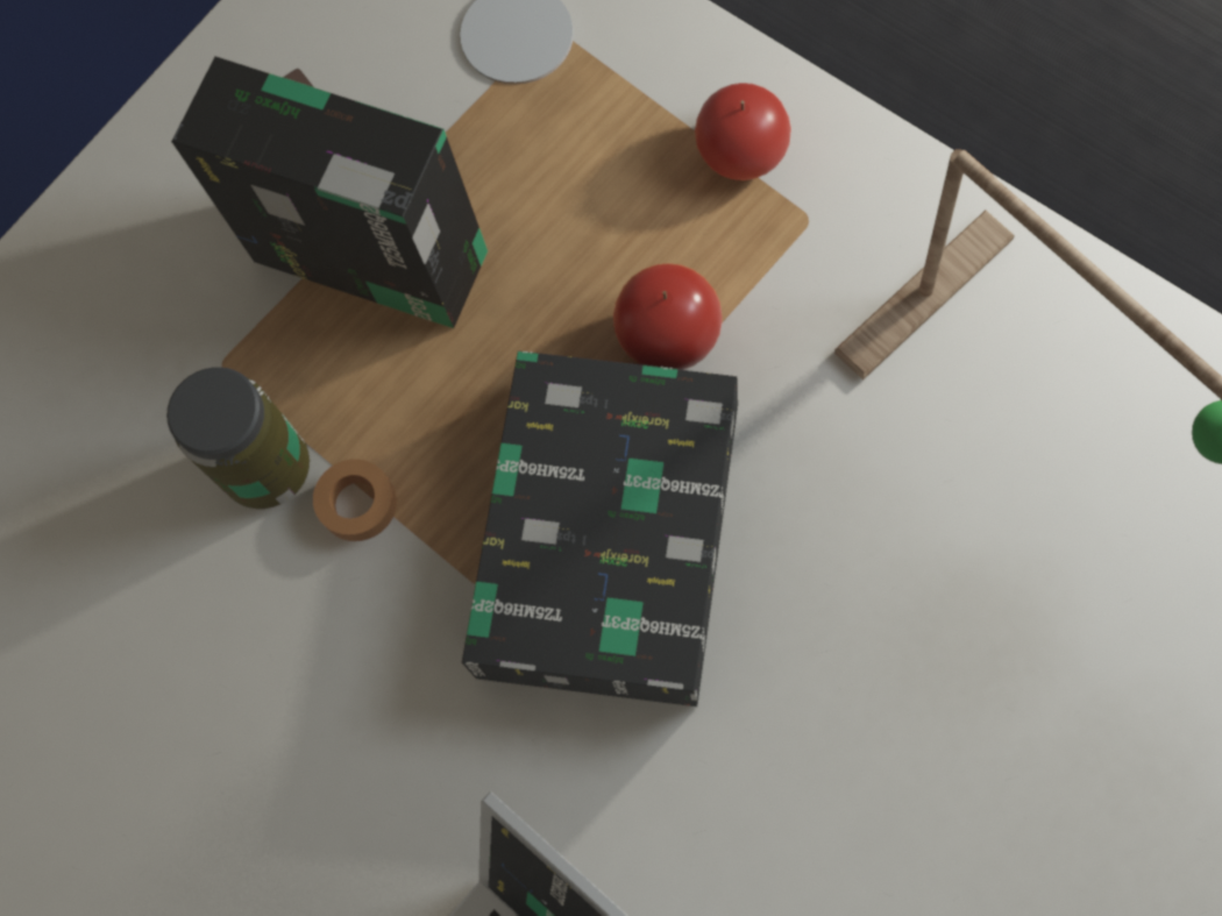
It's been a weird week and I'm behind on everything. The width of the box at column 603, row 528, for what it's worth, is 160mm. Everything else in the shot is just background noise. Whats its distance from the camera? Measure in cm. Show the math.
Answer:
Physical size ≈ 16.0 cm (as stated)
Edge pixels: (489, 511), (718, 542)
Apparent size = √((718 - 489)² + (542 - 511)²) = 231 px
Focal length ≈ 1650 px
Distance = focal length · physical size / apparent size = 1650 · 16.0 / 231 = 114.3 cm
